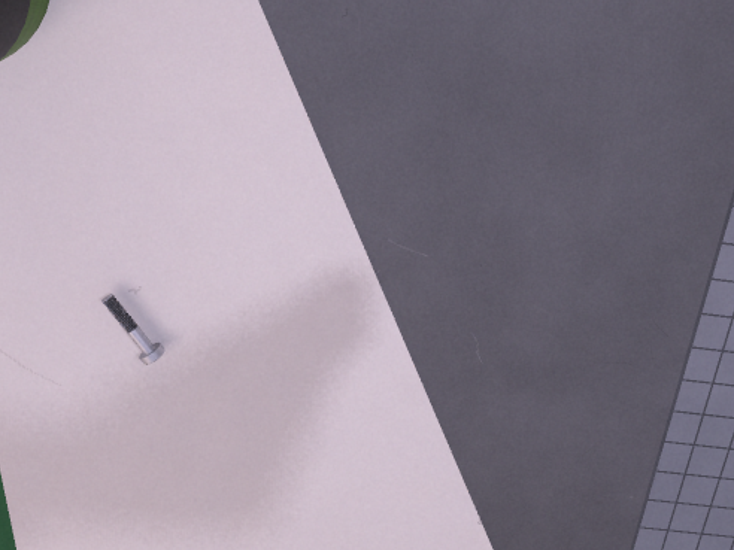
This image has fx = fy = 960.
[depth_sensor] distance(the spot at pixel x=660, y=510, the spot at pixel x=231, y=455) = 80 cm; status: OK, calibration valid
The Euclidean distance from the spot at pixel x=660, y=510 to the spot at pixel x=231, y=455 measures 80 cm.
